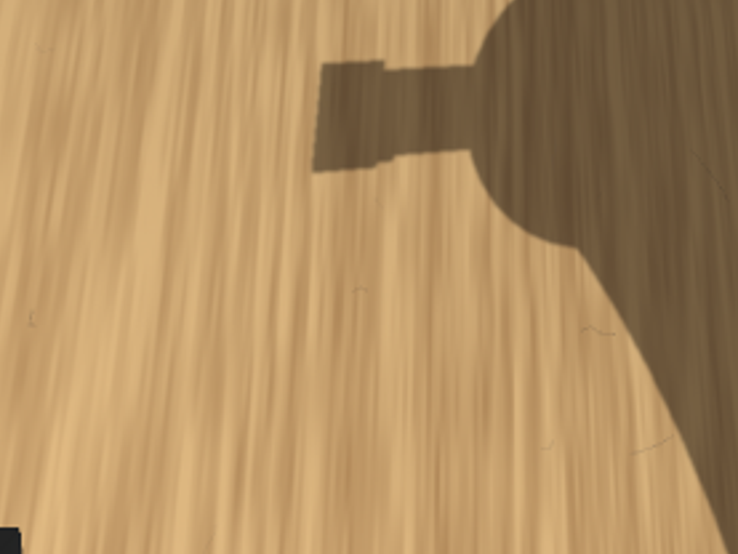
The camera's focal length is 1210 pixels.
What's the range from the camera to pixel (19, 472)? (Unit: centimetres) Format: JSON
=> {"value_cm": 35.4}
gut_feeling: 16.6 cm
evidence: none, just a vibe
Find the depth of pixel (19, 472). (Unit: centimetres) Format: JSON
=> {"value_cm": 35.4}
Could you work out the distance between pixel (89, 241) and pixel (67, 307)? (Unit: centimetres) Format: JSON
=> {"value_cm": 2.1}
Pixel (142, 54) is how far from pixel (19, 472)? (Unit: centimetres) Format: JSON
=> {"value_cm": 13.5}
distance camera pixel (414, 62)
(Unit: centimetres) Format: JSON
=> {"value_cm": 42.4}
